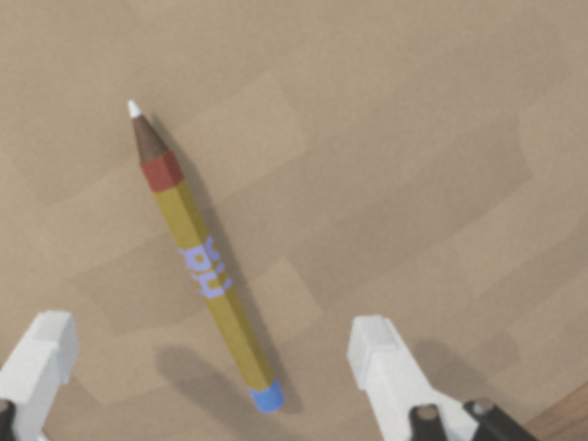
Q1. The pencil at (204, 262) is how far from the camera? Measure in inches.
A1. 5.7 in

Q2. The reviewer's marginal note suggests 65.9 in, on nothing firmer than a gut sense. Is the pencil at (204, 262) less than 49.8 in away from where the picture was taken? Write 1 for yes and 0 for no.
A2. 1

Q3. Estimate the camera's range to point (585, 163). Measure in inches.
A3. 6.5 in

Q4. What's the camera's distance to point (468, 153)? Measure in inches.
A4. 6.1 in

